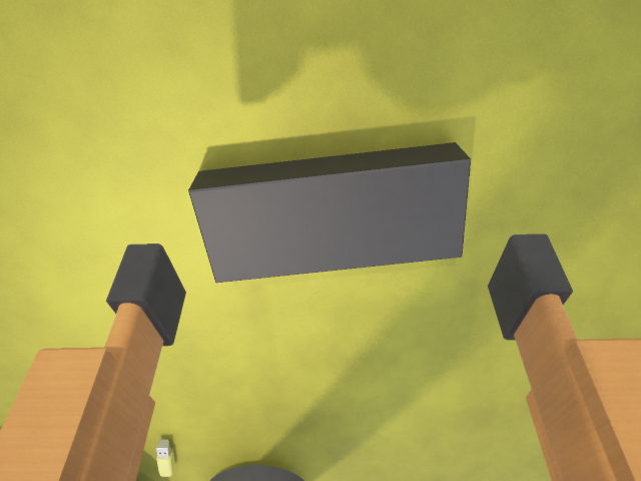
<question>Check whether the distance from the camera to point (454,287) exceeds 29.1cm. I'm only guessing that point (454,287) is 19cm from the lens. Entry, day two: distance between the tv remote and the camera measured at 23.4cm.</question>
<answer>no</answer>
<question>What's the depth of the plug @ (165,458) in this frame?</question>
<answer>31.5cm</answer>
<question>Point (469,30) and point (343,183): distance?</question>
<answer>8.2cm</answer>
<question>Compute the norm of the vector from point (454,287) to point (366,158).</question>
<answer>10.3cm</answer>
